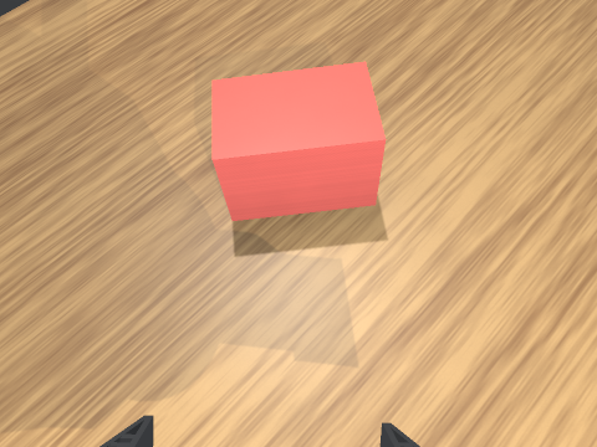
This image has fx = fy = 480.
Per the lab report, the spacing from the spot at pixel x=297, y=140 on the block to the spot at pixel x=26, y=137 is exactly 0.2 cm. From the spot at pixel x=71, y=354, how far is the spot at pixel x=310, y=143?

0.153 m

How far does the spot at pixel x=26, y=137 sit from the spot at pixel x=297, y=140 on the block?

0.2 cm can't be right. It looks like about 0.197 m.

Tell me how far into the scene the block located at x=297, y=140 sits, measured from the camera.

0.22 m

